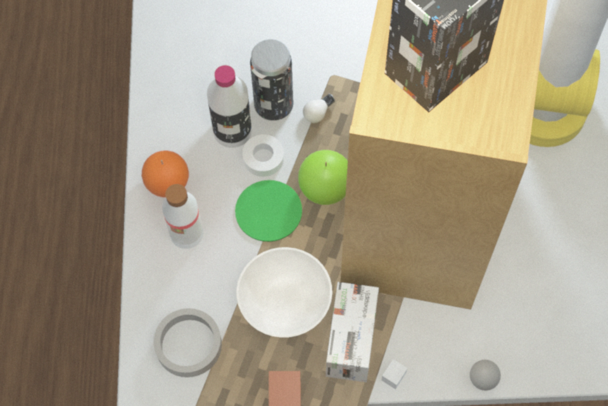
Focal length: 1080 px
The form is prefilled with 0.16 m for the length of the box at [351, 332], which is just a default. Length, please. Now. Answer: Roughly 0.13 m
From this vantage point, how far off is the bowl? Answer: Roughly 1.58 m
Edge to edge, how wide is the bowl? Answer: Roughly 0.14 m
